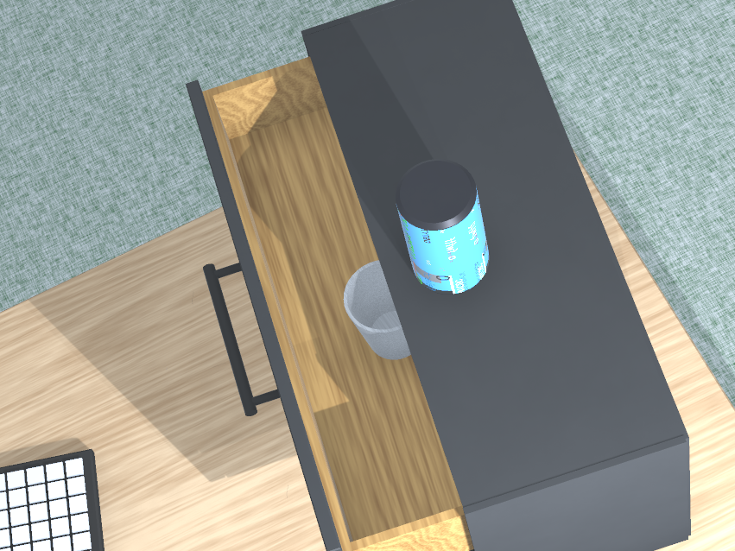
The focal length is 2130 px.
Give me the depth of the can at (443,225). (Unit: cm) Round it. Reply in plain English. Around 171 centimeters.
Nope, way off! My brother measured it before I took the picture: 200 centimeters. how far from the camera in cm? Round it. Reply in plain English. Based on your figure, 200 centimeters.
